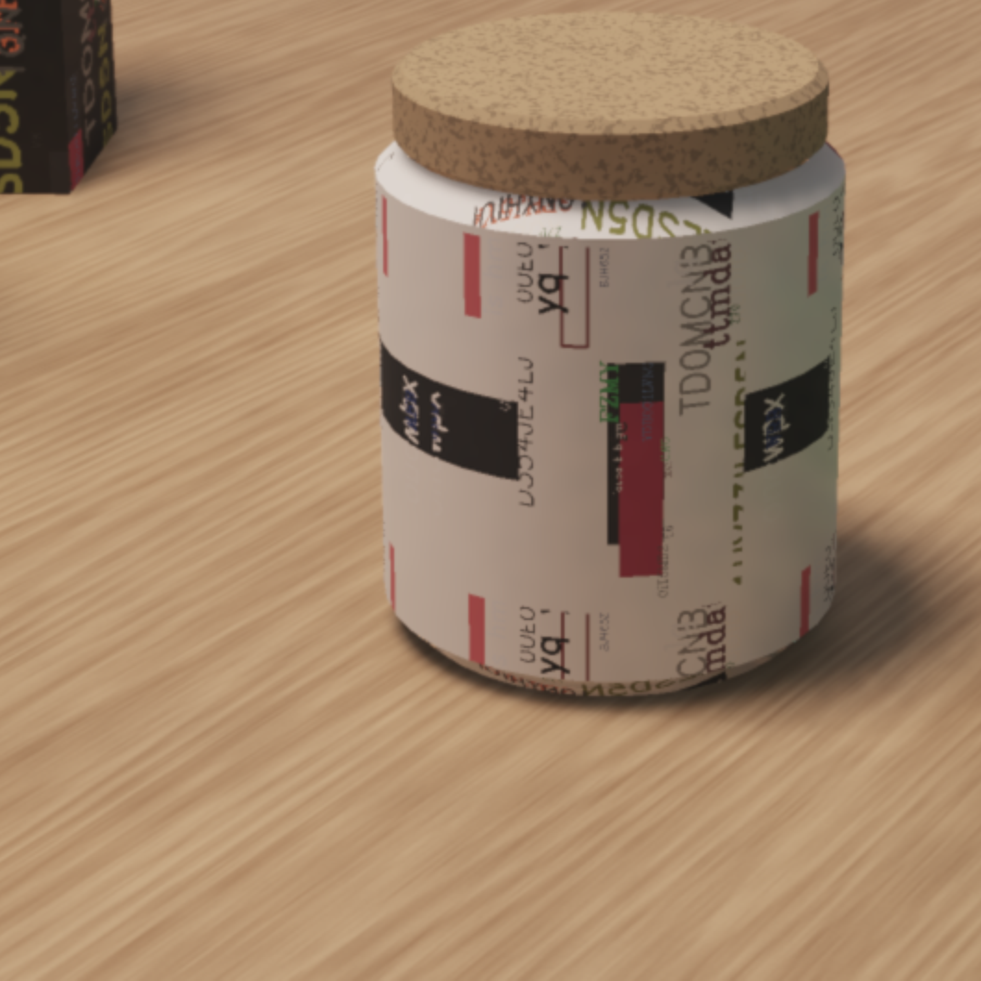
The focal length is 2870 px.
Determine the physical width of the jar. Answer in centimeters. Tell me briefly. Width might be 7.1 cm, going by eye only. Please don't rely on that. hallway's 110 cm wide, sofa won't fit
The span of the jar from edge to edge is 8.6 cm.
